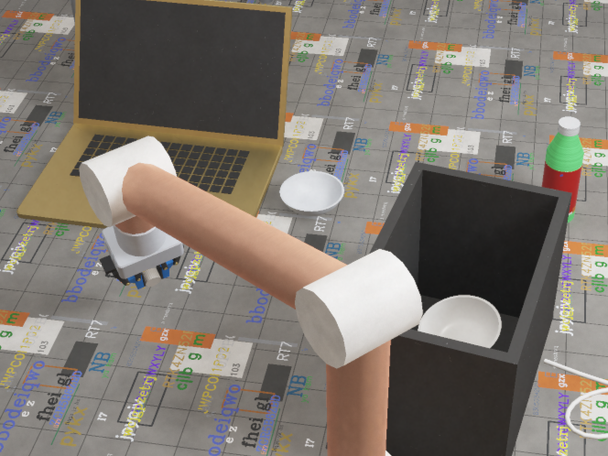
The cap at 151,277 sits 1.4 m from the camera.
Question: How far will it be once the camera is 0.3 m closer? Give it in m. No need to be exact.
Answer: 1.1 m

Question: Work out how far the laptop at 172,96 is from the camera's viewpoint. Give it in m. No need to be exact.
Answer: 1.8 m

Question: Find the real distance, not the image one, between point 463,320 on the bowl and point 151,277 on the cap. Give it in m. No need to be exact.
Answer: 0.4 m

